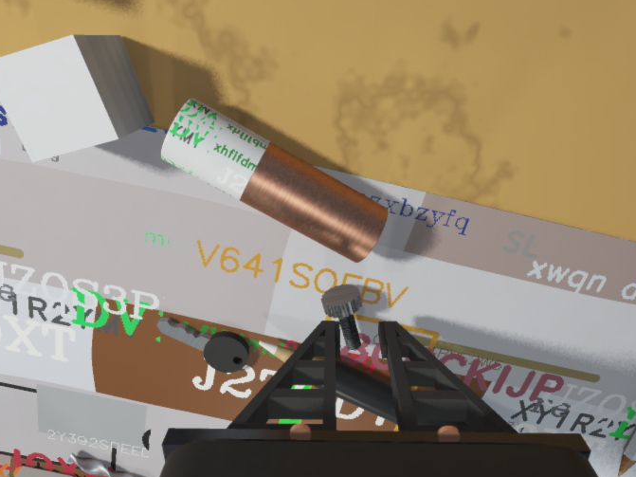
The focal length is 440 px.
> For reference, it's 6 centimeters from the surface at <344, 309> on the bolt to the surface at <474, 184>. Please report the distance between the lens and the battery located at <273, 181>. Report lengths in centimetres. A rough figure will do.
13 centimeters.
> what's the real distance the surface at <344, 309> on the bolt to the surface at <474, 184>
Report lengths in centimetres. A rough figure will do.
6 centimeters.
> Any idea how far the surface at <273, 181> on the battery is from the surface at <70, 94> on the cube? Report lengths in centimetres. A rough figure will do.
6 centimeters.
